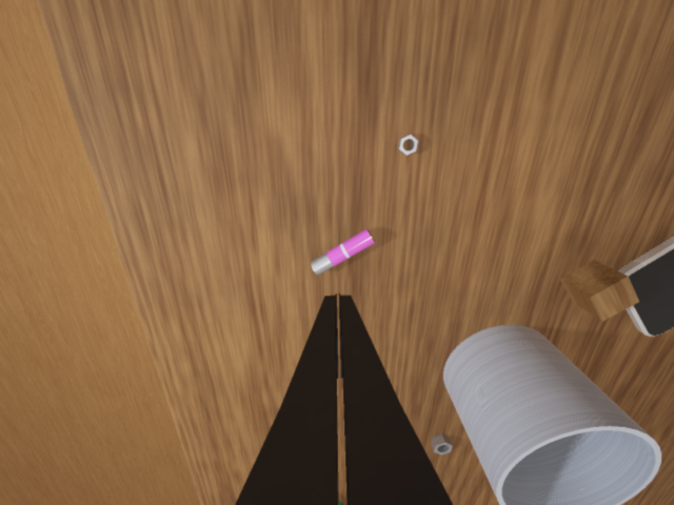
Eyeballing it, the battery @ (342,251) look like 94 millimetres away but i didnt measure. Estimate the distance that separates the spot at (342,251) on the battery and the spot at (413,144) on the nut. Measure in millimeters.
76

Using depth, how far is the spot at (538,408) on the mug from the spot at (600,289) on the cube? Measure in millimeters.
88

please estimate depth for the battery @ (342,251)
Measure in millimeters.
180

